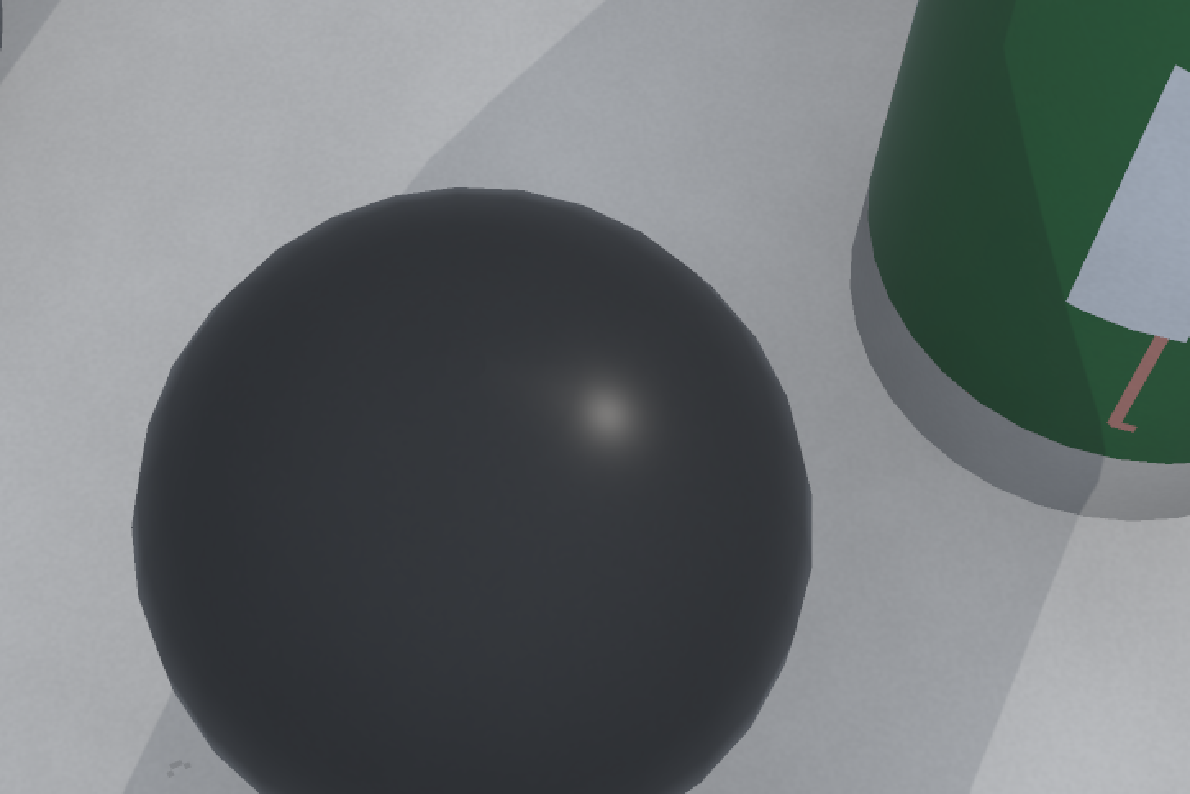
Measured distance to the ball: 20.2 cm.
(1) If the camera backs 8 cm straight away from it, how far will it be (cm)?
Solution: 28.2
